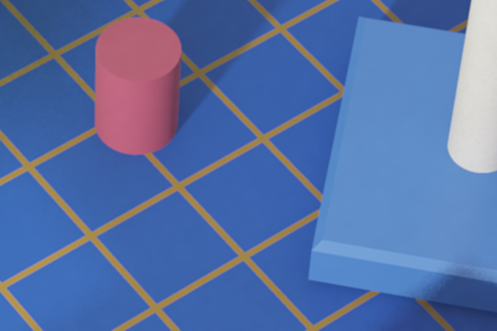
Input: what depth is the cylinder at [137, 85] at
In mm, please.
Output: Its depth is about 637 millimeters.
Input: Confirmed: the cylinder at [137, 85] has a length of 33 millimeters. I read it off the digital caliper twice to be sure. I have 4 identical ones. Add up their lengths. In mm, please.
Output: Going by the figure you gave, it's 132 millimeters.
